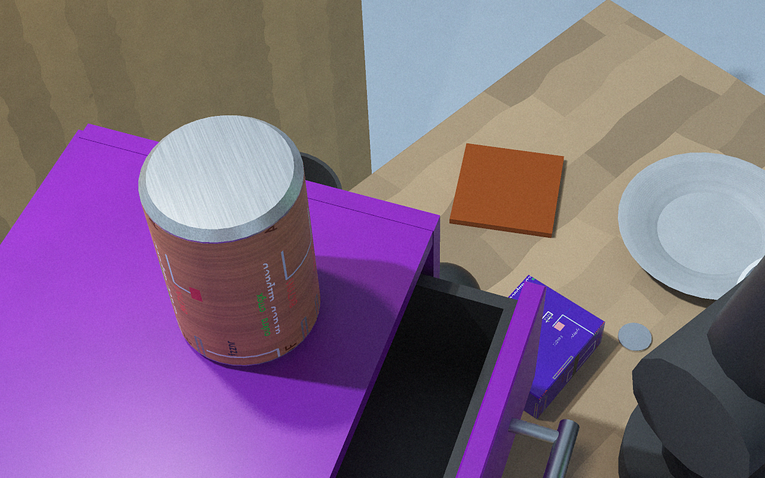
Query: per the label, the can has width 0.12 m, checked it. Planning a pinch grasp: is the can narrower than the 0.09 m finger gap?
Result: no
